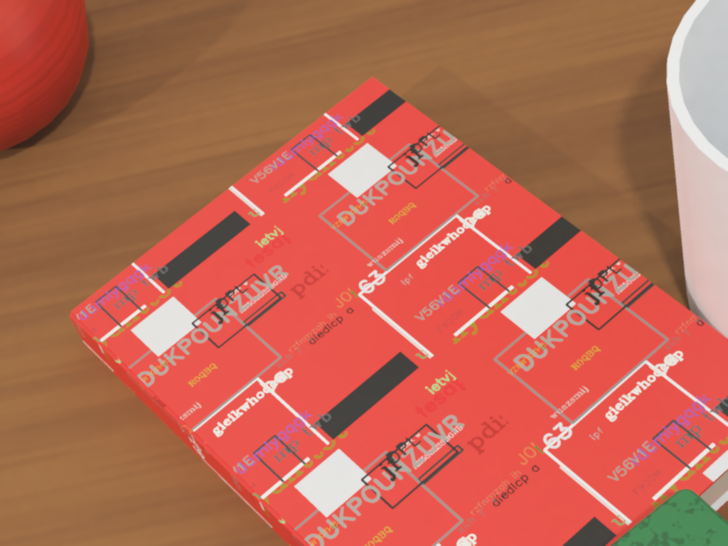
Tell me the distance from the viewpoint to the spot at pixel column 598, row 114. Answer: Depth: 601 millimeters.
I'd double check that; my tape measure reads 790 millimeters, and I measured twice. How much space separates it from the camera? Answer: 790 millimeters, going by the figure you gave.
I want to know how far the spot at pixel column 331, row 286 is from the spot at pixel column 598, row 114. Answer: I get 141 millimeters.
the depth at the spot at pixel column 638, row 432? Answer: 672 millimeters from the camera.
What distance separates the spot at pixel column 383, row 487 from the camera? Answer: The camera is 678 millimeters from the spot at pixel column 383, row 487.
